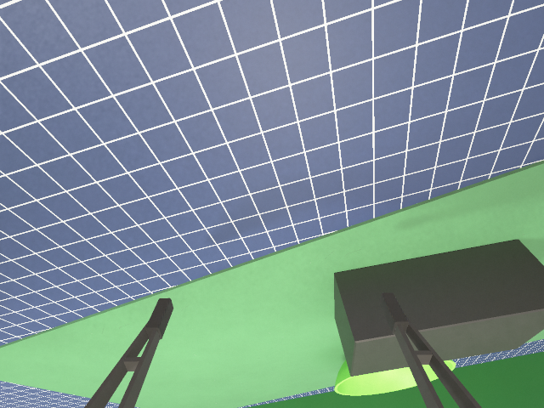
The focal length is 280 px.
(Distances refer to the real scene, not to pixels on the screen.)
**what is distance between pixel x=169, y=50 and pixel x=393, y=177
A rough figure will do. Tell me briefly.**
Estimated: 11 cm.

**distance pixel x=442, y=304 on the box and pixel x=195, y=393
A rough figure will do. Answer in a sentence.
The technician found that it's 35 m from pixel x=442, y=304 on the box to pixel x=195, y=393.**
Roughly 35 cm. The 35 m figure must have the wrong number or unit.

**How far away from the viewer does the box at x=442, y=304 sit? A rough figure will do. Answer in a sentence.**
Its depth is about 16 cm.

